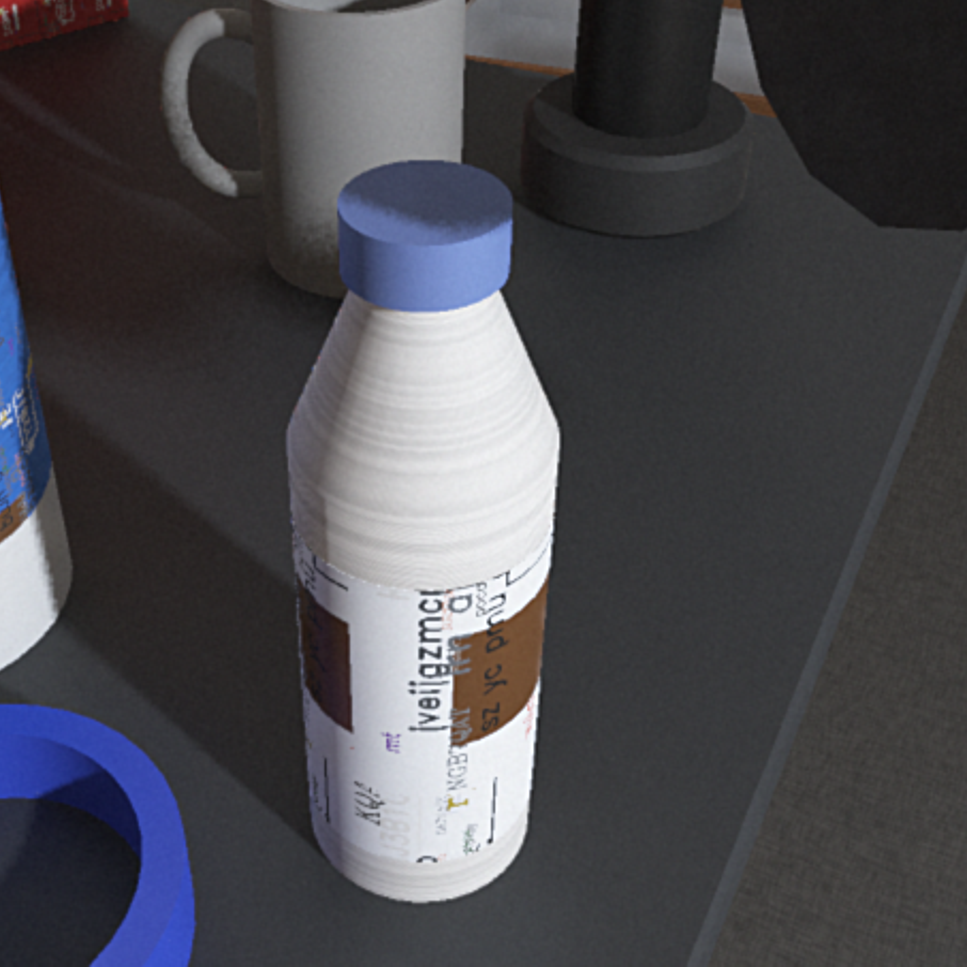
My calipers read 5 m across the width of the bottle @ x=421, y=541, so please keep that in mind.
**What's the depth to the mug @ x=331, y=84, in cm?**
47.8 cm

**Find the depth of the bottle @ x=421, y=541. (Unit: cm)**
26.2 cm

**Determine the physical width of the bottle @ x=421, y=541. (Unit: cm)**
That 5 m doesn't fit this picture. I'd estimate 5 cm.

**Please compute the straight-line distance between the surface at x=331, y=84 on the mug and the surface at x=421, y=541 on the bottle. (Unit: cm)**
25.7 cm

